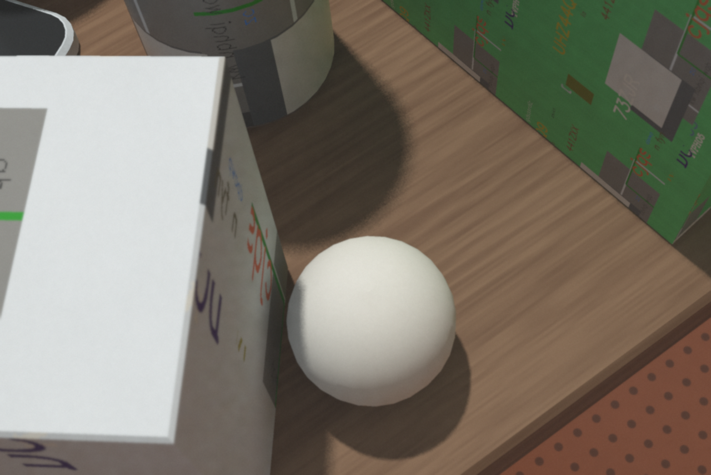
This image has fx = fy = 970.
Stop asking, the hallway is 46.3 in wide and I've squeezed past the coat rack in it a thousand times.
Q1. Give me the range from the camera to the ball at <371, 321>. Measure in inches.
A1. Maybe 8.2 in.

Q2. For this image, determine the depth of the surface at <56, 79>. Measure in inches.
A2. About 6.8 in.

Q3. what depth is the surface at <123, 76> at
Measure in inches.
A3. Around 6.7 in.

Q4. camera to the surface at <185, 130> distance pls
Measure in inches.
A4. About 6.5 in.

